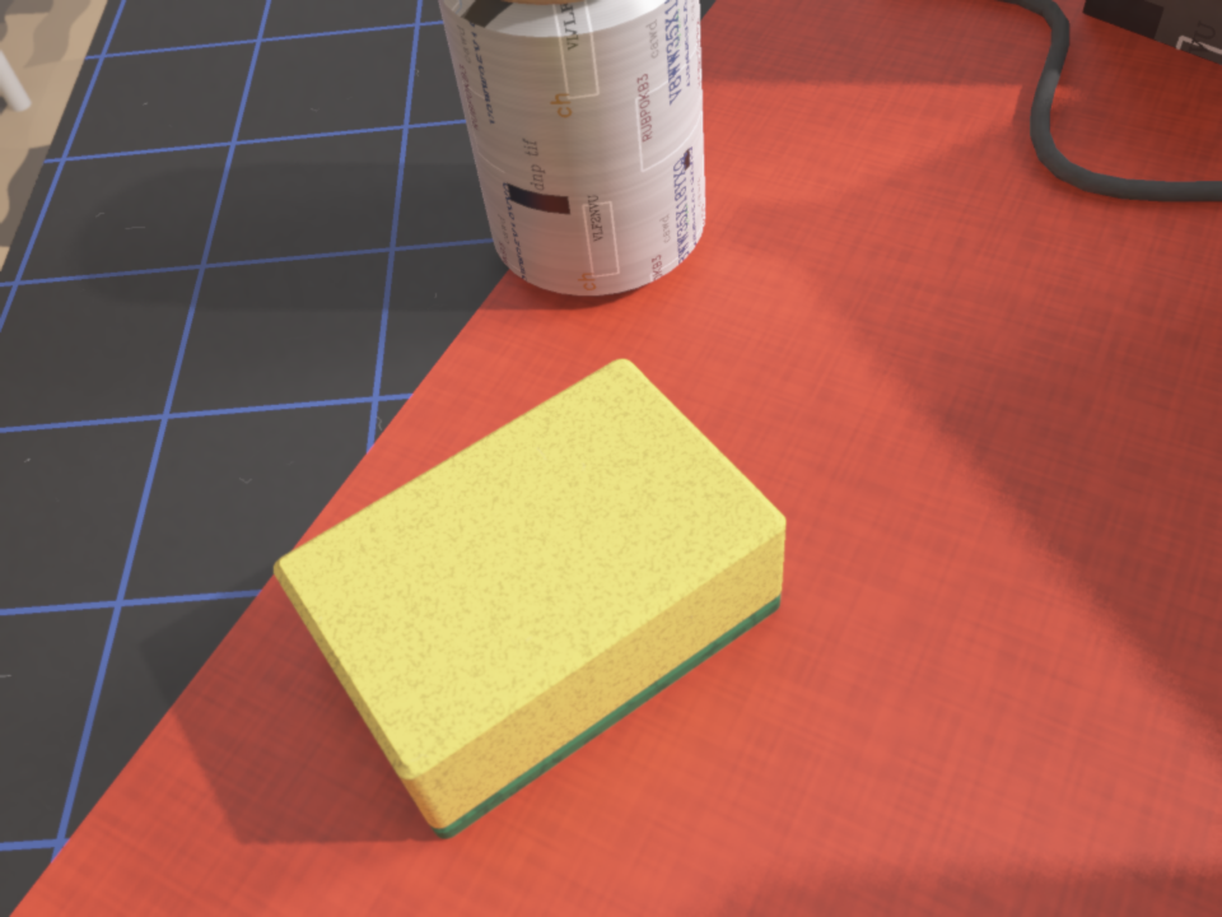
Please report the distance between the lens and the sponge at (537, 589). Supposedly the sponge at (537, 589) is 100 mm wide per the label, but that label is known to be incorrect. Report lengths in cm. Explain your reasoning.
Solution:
Actual size ≈ 9.2 cm
Opposite edges: (356, 704), (736, 469)
Size in the image = sqrt((736 - 356)^2 + (704 - 469)^2) = 447 px
Focal length ≈ 1160 px
Depth = focal length * actual size / size in the image = 1160 * 9.2 / 447 = 23.9 cm
